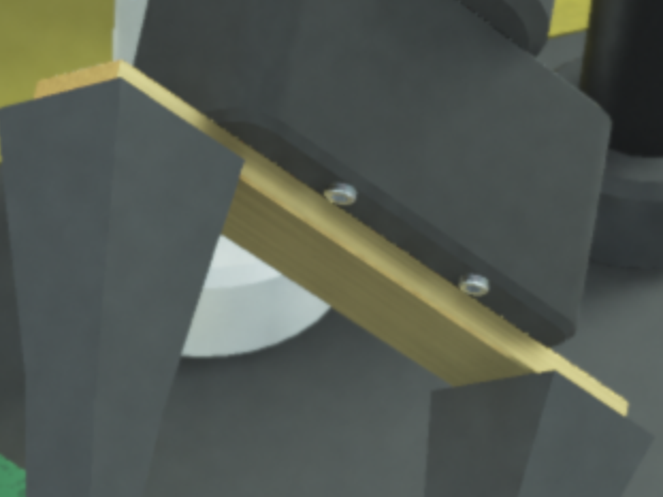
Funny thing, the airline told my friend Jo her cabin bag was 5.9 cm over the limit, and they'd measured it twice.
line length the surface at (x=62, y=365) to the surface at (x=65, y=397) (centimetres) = 0.5
